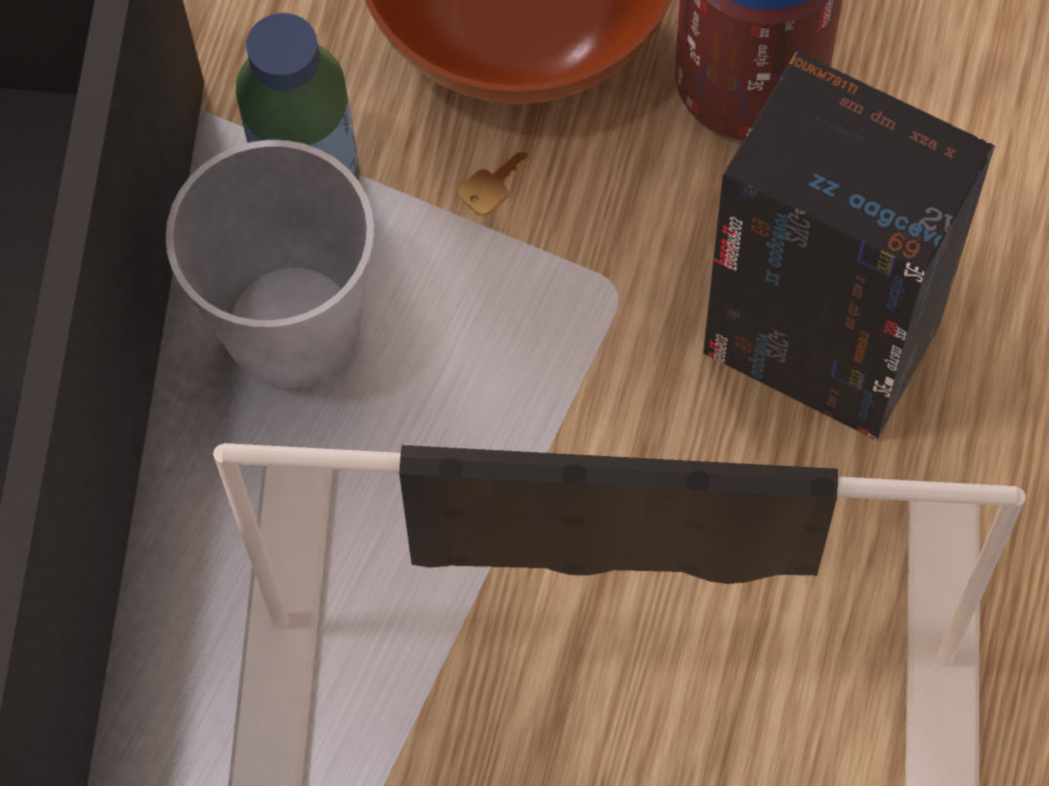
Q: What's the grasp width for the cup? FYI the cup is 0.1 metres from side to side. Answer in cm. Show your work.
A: Real size ≈ 10.0 cm (as stated)
There's nothing to calculate: the width is 10.0 cm.
